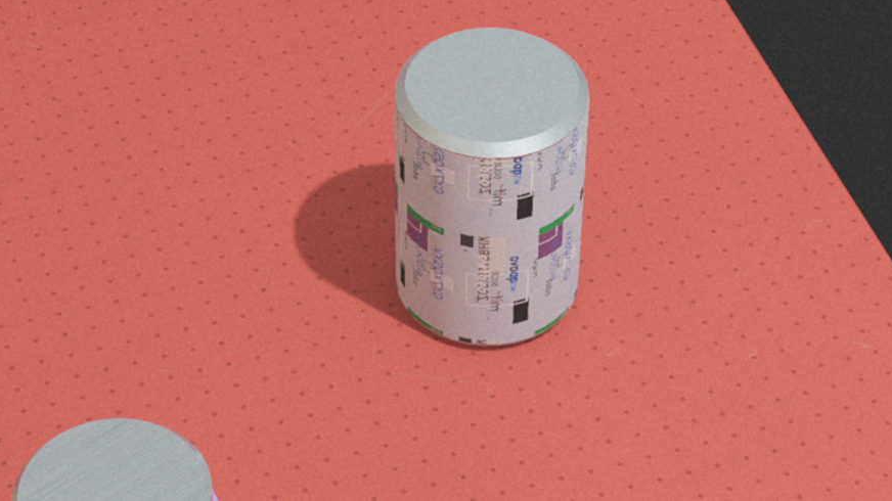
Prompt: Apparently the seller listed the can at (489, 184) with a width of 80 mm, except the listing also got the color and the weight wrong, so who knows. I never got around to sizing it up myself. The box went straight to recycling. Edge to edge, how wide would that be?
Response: About 72 mm

